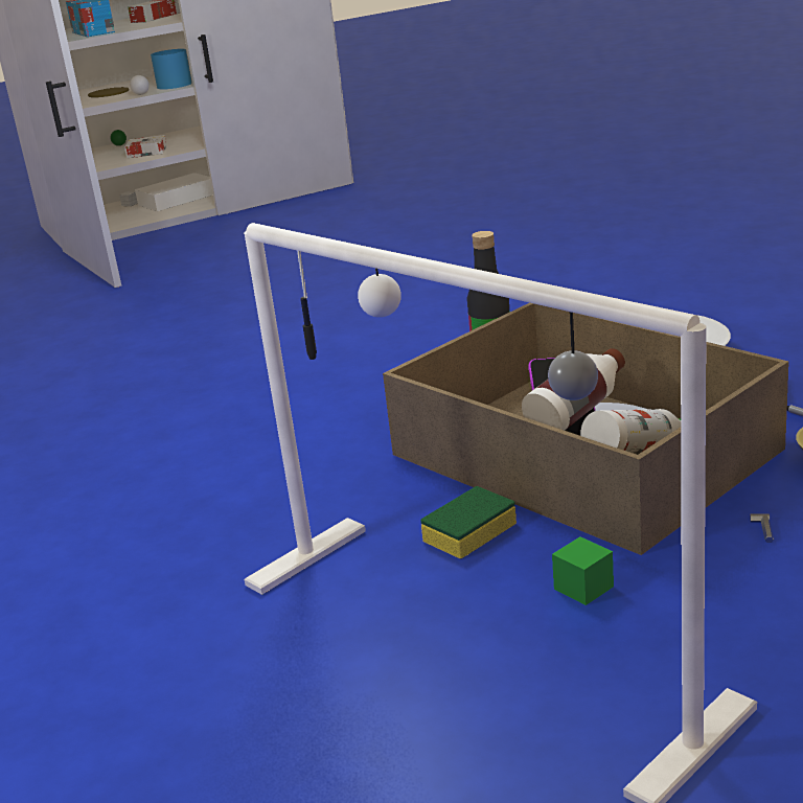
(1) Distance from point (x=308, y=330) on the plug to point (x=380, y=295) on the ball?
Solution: Straight line: 13.6 cm.
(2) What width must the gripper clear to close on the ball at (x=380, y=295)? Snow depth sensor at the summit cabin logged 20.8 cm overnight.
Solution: Maybe 3.8 cm.
